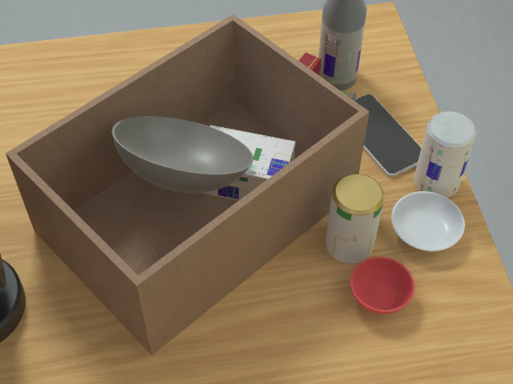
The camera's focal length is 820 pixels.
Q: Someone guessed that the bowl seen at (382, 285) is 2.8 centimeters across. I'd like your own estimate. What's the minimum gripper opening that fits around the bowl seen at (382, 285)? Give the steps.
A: Depth: about 106.9 cm
Opposite edges: (360, 263), (404, 307)
Apparent size = sqrt((404 - 360)^2 + (307 - 263)^2) = 62 px
Physical size = depth * apparent size / focal length = 106.9 * 62 / 820 = 8.1 cm
